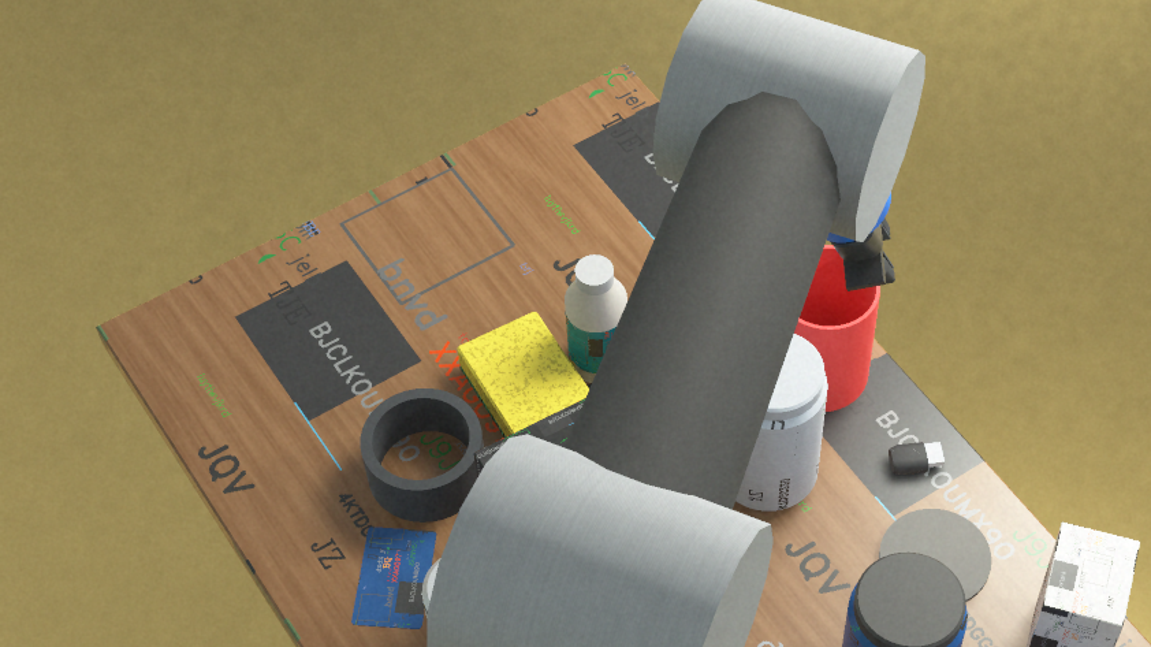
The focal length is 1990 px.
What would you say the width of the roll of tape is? Probably around 9 centimeters.
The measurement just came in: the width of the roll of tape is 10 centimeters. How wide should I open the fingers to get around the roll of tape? 10 centimeters
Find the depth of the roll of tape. 173 centimeters from the camera.
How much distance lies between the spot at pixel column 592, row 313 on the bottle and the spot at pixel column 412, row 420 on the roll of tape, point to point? 18 centimeters
